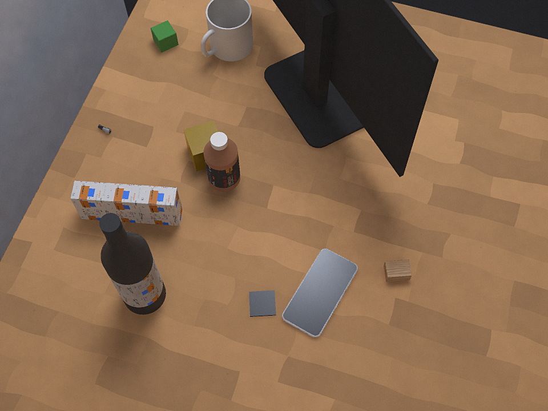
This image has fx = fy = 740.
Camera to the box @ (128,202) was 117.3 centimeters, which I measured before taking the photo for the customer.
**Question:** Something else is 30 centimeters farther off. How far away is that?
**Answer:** 147.3 centimeters

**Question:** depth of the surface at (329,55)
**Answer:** roughly 120.9 centimeters

